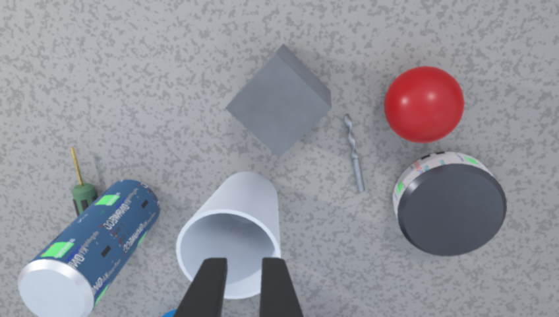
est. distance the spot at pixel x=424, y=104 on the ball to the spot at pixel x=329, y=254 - 18 centimetres
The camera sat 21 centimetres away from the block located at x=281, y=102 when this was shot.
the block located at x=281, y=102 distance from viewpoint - 21 centimetres
